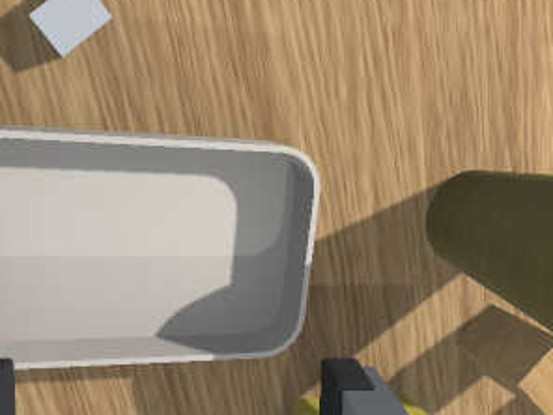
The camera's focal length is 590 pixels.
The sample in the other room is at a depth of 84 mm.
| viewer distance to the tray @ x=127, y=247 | 279 mm |
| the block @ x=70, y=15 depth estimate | 239 mm |
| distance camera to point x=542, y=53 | 345 mm |
